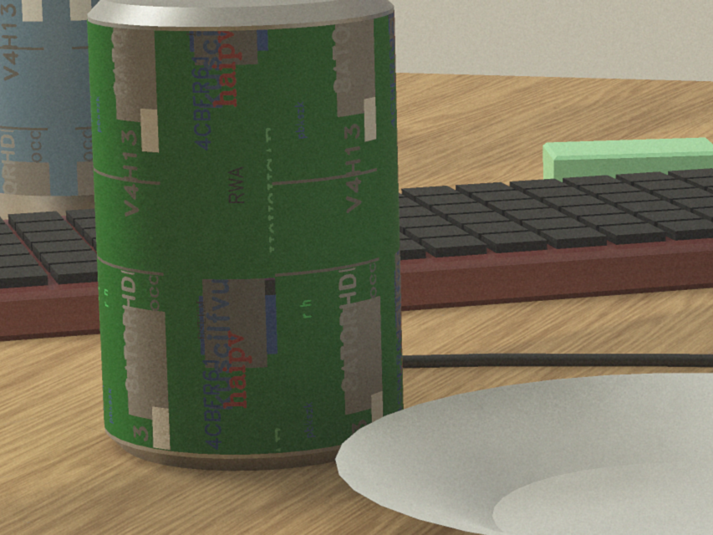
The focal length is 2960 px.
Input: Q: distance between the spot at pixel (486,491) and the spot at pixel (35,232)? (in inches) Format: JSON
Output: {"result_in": 12.2}
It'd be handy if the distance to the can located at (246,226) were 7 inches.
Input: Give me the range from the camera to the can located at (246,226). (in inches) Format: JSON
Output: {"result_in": 27.1}
